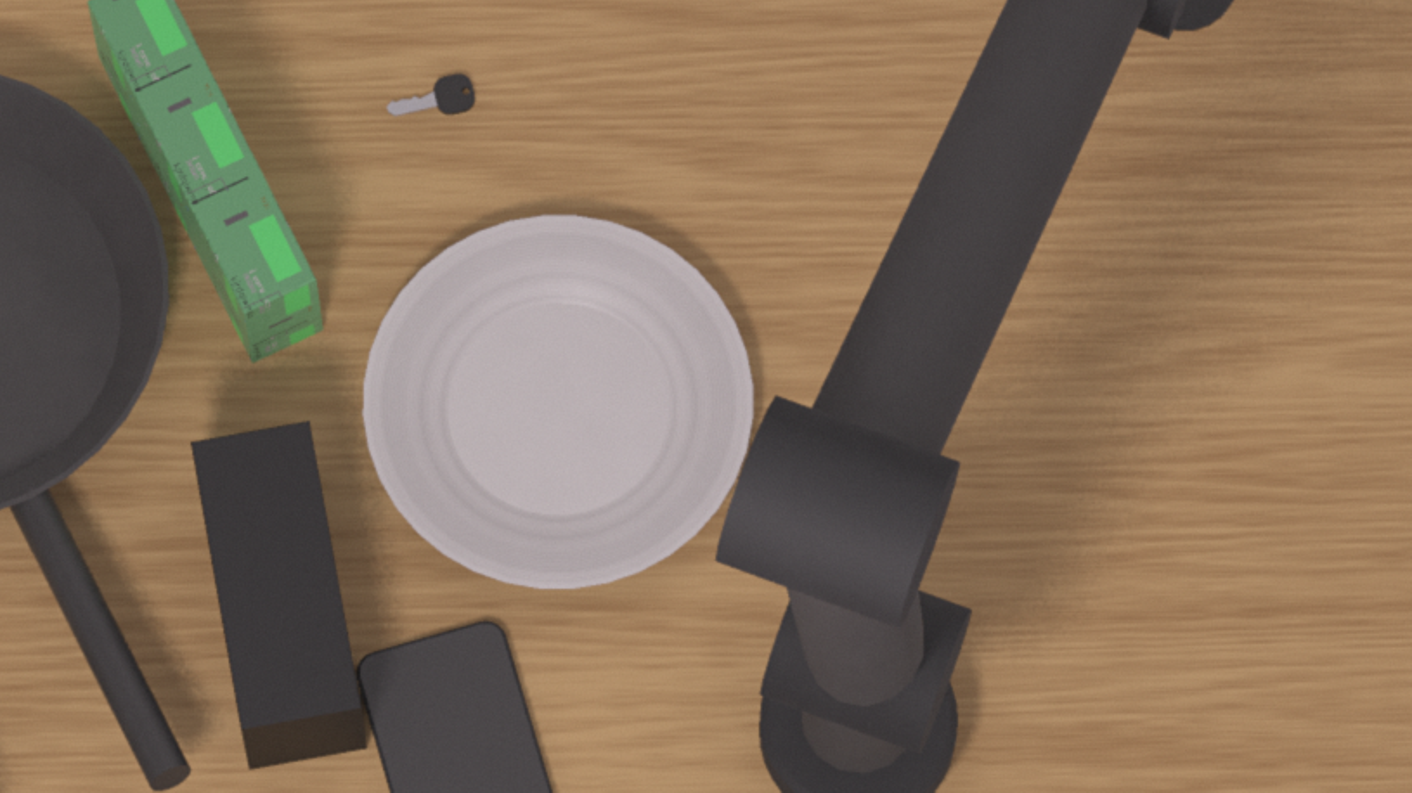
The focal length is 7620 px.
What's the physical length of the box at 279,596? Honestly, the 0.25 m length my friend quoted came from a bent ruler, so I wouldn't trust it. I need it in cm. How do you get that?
Depth ≈ 375.4 cm
Edges: (249, 431), (308, 758)
Apparent span = sqrt((308 - 249)^2 + (758 - 431)^2) = 332 px
Real span = depth * apparent span / focal length = 375.4 * 332 / 7620 = 16.4 cm
